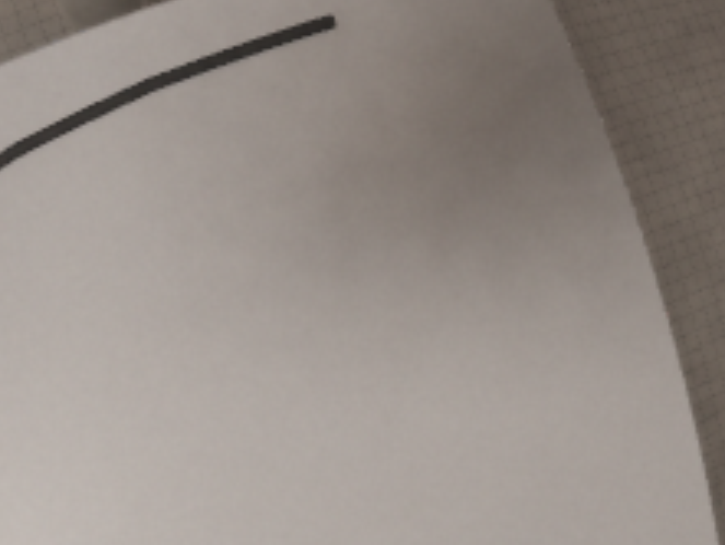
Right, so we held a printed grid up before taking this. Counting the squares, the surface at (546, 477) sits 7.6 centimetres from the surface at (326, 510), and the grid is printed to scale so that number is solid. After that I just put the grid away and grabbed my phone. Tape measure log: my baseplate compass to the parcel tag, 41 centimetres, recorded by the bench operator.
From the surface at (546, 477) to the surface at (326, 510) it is 7.6 centimetres.
